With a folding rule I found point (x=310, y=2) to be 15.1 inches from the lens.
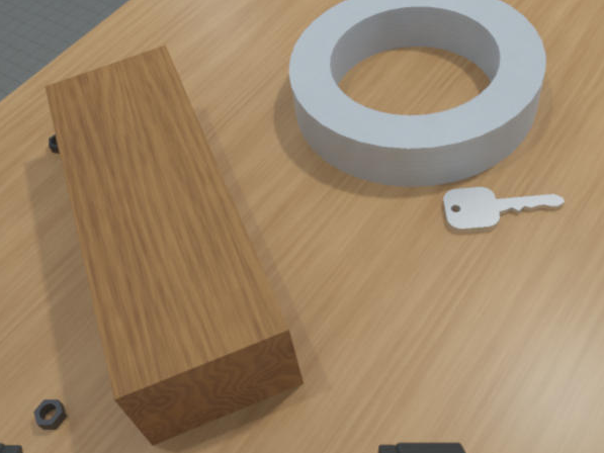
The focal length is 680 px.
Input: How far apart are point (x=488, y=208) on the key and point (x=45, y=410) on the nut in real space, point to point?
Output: I get 7.4 inches.
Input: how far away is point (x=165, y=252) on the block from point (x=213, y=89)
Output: 5.4 inches
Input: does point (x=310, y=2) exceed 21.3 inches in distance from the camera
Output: nope
